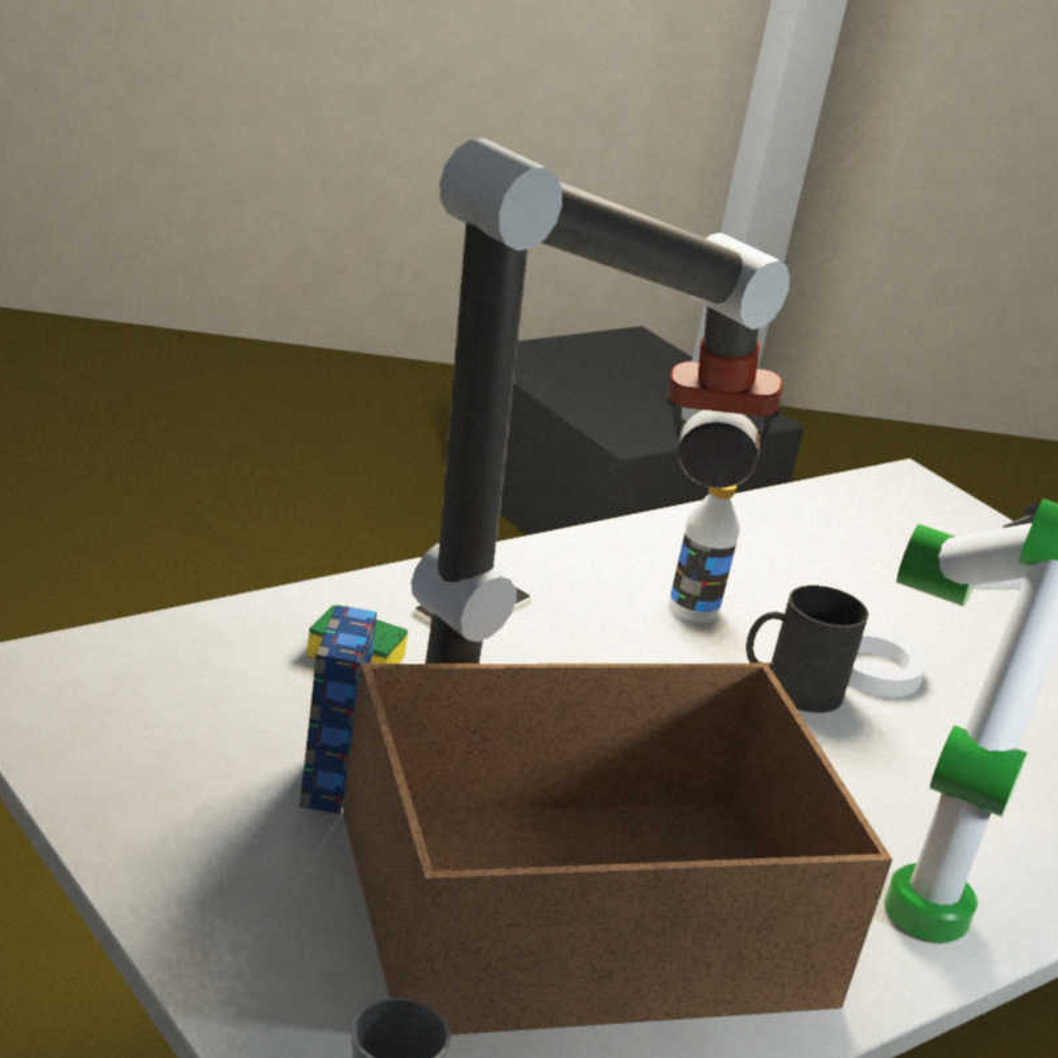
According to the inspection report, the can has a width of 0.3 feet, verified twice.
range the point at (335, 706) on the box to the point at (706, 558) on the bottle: 2.2 feet
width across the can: 0.3 feet
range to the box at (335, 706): 5.8 feet
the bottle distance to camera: 7.5 feet
